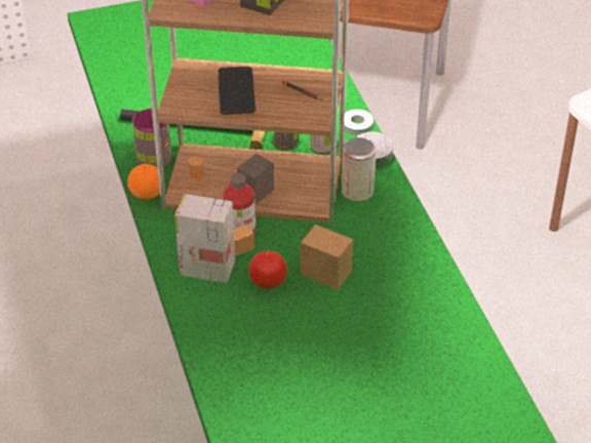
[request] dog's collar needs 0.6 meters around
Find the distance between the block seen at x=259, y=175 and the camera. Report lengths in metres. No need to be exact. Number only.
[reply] 2.7
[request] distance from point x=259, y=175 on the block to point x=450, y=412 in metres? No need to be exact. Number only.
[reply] 0.6
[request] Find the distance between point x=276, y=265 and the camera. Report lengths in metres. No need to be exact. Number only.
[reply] 2.5
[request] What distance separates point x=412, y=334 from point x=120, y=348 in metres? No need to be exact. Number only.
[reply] 1.3
